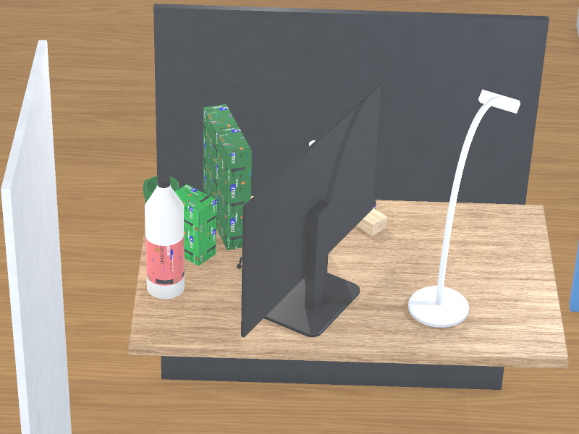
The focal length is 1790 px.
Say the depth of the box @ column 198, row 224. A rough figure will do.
418 cm or so.
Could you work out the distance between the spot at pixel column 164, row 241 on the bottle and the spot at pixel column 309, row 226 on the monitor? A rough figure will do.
I get 33 cm.
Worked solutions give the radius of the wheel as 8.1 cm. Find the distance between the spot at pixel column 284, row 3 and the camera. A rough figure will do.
Around 712 cm.
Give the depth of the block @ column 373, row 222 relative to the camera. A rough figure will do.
Looks like 435 cm.
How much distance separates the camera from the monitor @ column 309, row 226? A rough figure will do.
Its depth is about 399 cm.
